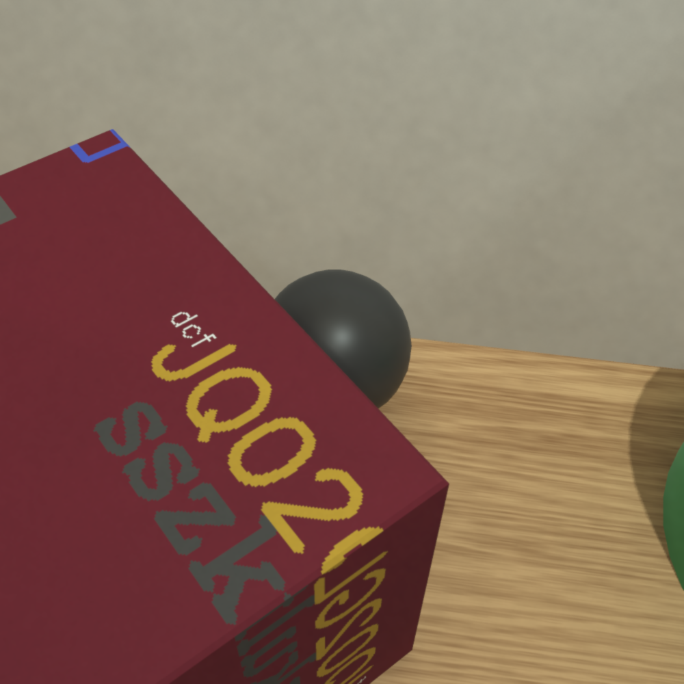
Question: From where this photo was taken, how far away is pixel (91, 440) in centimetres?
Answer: 13.8 cm

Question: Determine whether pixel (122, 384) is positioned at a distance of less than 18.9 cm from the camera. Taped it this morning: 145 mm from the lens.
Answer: Yes

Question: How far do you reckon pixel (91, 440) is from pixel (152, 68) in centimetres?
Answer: 51.9 cm

